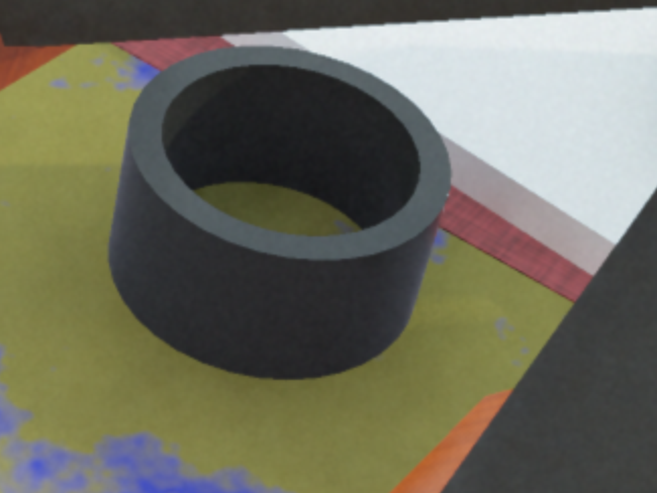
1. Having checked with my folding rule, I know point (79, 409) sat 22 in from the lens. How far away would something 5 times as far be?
110 in
